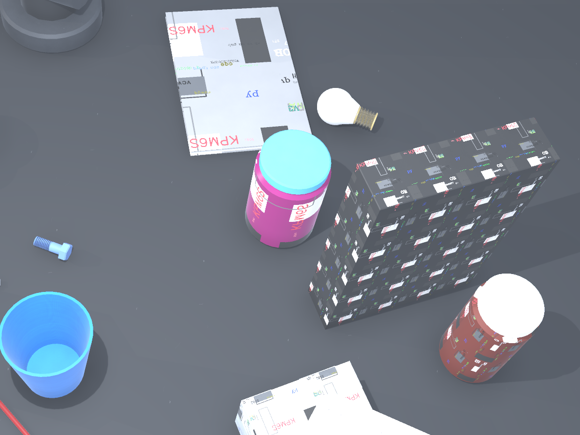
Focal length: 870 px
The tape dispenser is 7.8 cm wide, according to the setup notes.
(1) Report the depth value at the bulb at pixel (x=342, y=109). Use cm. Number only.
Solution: 114.2
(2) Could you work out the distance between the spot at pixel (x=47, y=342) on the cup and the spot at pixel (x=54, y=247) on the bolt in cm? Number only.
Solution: 11.5
